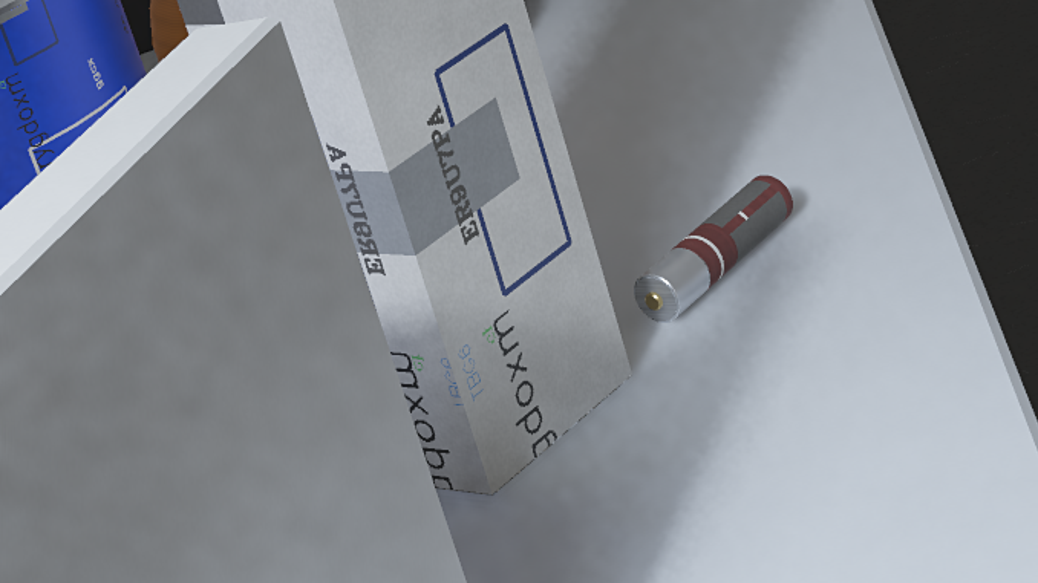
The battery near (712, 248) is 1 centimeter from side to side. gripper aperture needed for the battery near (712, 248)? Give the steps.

Real span = 1.0 cm (given)
Answer: 1.0 cm
